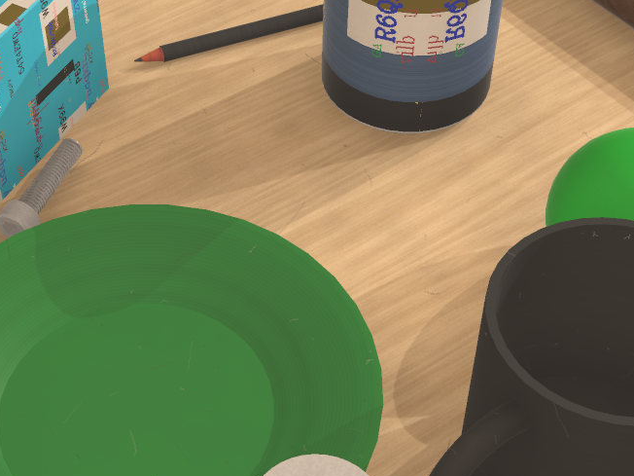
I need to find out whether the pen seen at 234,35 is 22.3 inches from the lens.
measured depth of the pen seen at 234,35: 24.5 inches
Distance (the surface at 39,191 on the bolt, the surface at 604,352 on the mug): 9 inches
